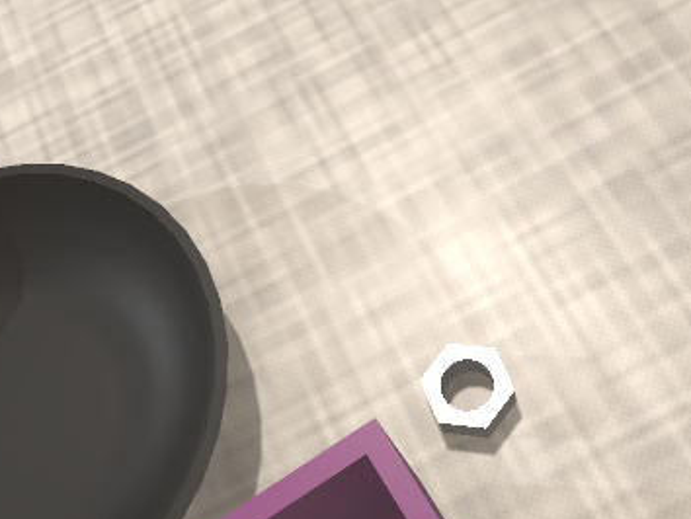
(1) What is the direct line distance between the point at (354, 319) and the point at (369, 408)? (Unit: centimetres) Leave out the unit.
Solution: 2.4
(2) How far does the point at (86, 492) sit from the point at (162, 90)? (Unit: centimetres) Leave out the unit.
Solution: 12.1
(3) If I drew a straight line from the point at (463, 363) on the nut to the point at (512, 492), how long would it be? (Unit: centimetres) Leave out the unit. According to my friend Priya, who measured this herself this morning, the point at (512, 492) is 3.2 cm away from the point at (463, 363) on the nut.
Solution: 3.2
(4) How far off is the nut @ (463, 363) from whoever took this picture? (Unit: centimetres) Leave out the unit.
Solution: 24
